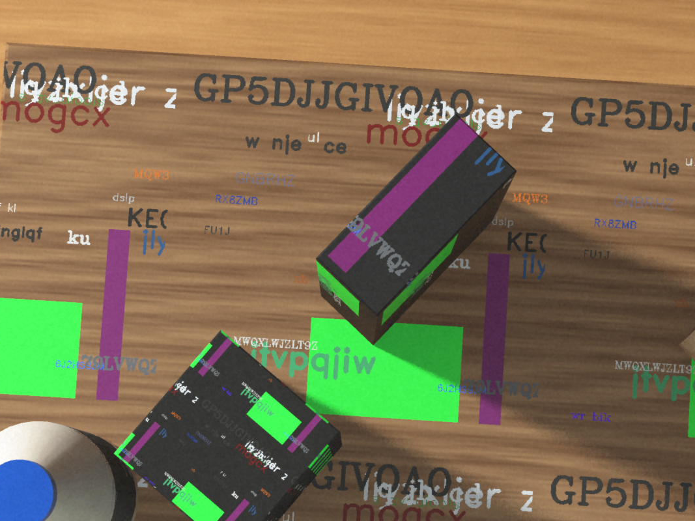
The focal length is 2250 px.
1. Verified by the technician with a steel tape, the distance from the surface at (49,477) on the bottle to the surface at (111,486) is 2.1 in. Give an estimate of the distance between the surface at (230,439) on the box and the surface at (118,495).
3.9 in
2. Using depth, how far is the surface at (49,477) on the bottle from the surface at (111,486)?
2.1 in
